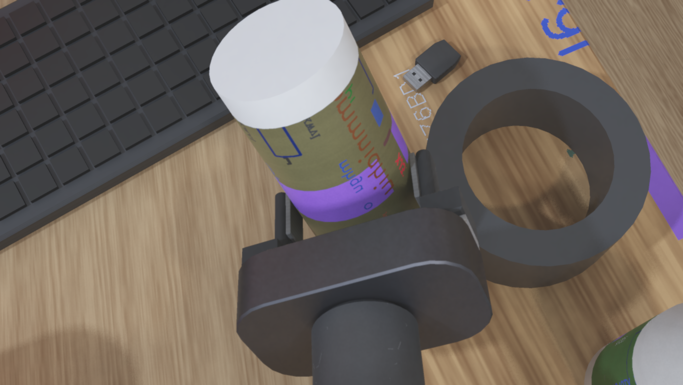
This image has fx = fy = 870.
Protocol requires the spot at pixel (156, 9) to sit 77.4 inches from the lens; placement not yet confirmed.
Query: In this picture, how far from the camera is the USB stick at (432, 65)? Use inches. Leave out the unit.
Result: 19.6
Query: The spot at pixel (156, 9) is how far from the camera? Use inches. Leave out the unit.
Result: 19.8
